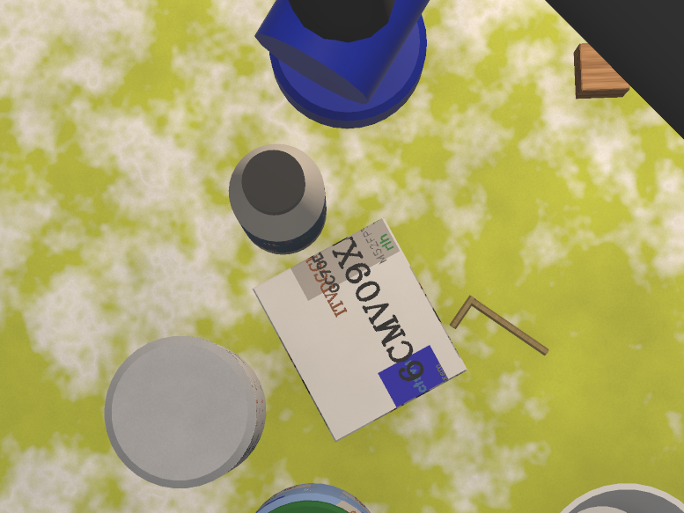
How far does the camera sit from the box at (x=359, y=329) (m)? approximately 0.922 m
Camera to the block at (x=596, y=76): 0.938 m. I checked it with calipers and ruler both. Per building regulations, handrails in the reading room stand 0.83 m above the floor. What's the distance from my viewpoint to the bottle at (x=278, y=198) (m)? approximately 0.825 m
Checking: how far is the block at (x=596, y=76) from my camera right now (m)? 0.938 m
